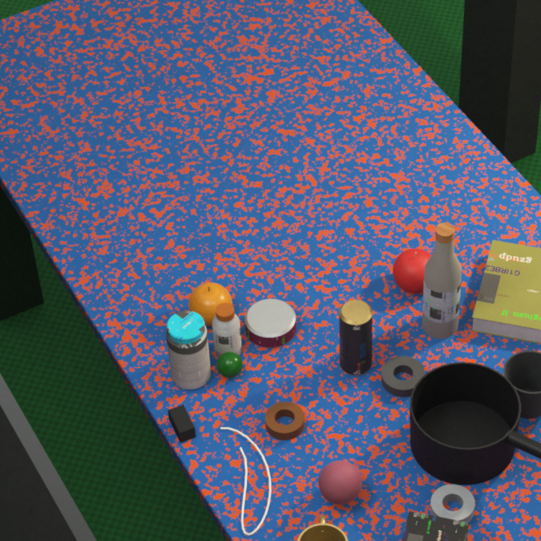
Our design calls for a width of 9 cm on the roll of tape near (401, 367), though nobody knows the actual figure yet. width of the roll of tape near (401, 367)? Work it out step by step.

Depth ~ 284.0 cm
Edges: (384, 364), (415, 384)
Span in pixels = sqrt((415 - 384)**2 + (384 - 364)**2) = 37 px
Focal length ~ 1760 px
Physical span = depth * span in pixels / focal length = 284.0 * 37 / 1760 = 6.0 cm
